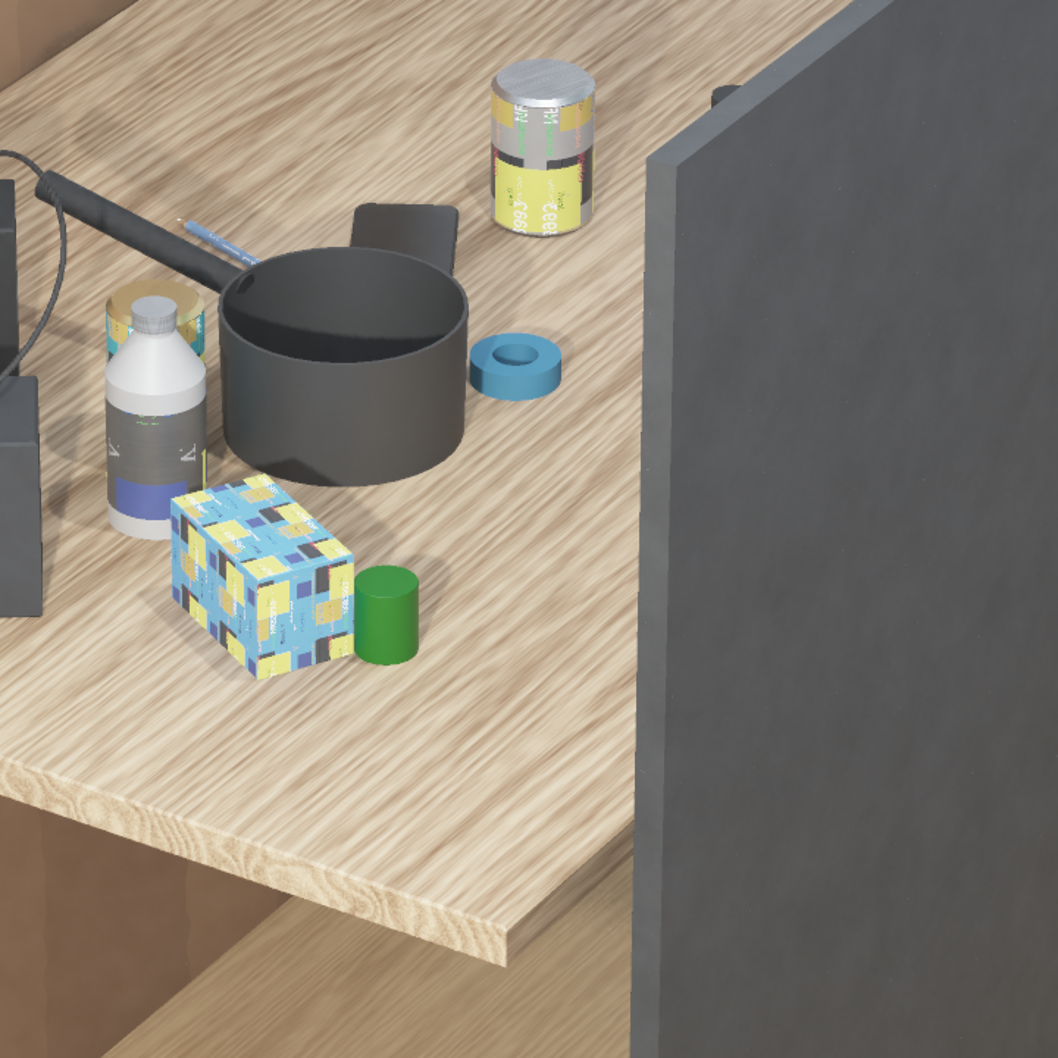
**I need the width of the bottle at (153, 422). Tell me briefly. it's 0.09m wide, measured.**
Width-wise, the bottle at (153, 422) comes in at 0.09m.

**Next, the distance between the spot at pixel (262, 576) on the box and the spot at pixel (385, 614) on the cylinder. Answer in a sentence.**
A straight line from the spot at pixel (262, 576) on the box to the spot at pixel (385, 614) on the cylinder would be 0.12m long.

